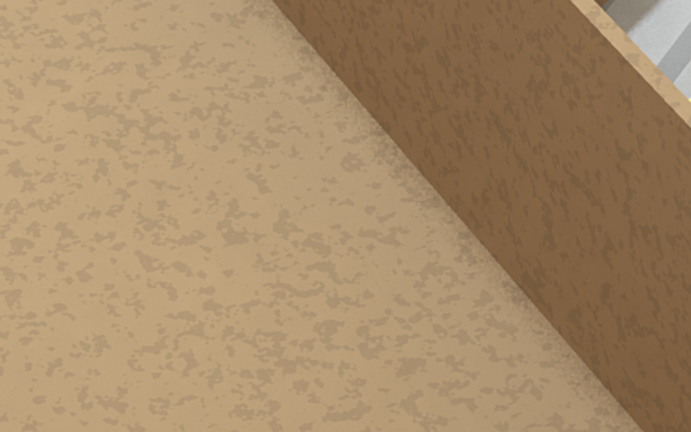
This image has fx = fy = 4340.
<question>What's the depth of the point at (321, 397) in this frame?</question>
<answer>around 118.6cm</answer>
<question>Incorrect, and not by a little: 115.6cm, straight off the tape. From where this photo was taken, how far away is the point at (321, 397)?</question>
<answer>115.6cm</answer>
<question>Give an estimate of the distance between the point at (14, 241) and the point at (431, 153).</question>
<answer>around 11.9cm</answer>
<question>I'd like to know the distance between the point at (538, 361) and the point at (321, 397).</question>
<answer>around 6cm</answer>
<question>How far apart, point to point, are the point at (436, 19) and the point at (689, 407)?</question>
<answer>around 13.5cm</answer>
